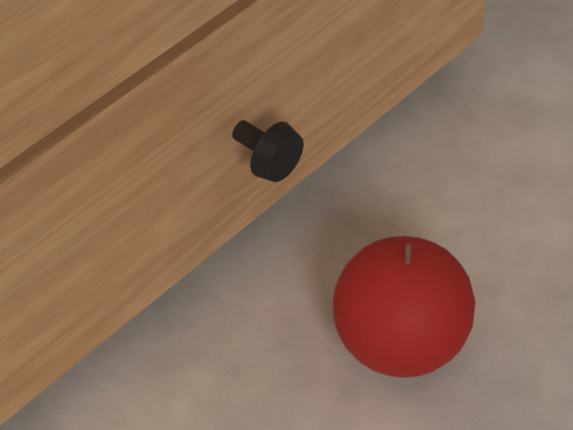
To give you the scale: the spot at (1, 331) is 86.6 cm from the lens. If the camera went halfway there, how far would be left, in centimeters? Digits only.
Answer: 43.3
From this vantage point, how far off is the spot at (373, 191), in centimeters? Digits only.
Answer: 105.9
